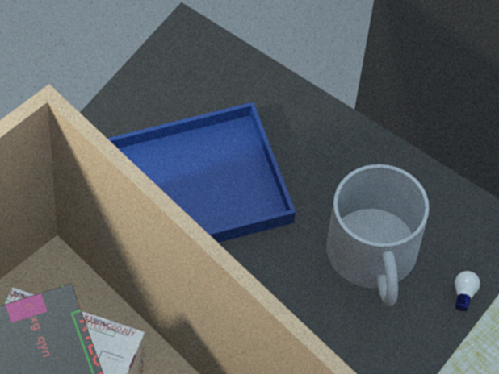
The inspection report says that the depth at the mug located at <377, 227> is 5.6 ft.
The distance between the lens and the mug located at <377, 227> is 5.6 ft.
